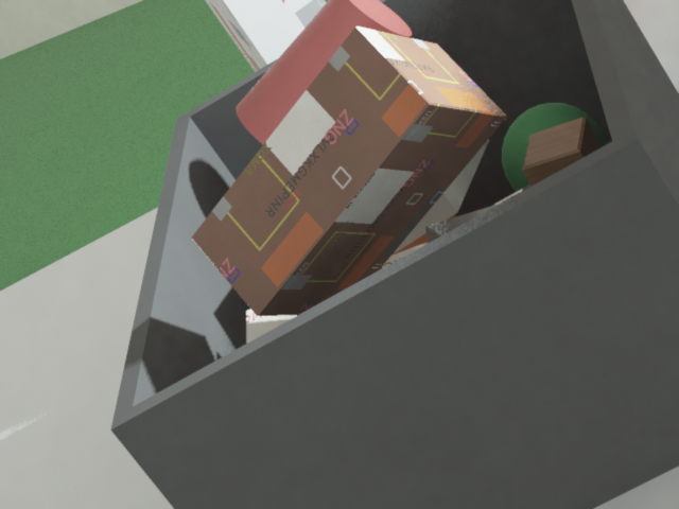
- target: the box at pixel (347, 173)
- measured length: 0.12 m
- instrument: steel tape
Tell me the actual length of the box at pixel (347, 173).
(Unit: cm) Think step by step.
Actual size ≈ 12.0 cm, as given
There's nothing to calculate: the length is 12.0 cm.
